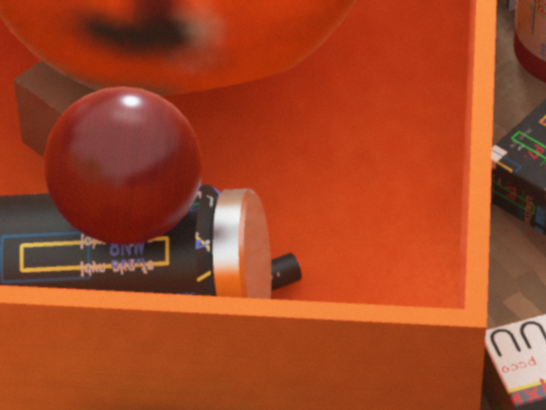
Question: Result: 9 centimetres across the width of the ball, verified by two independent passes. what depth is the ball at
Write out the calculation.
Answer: True size ~ 9.0 cm, as given
Edges: (67, 110), (178, 221)
Size in pixels = sqrt((178 - 67)**2 + (221 - 110)**2) = 157 px
Focal length ~ 2350 px
Distance = focal length * true size / size in pixels = 2350 * 9.0 / 157 = 134.7 cm
